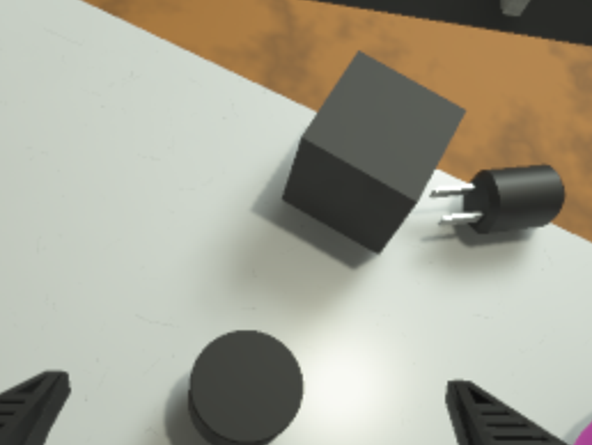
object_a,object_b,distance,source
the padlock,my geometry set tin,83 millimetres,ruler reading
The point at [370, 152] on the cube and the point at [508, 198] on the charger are 64 millimetres apart.
